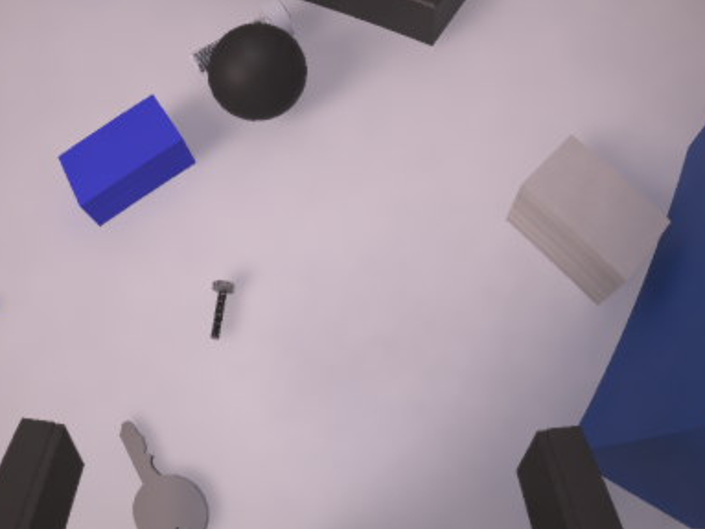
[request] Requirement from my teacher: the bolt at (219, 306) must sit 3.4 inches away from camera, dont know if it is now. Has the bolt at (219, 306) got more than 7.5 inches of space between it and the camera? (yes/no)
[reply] no
